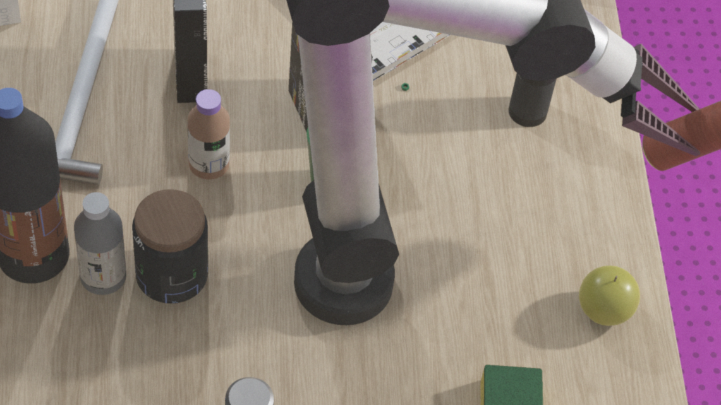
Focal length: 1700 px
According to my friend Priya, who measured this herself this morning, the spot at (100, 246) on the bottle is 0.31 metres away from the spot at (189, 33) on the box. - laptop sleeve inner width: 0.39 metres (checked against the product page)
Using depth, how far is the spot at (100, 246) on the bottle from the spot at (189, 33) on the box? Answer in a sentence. I'll go with the given 0.31 metres.
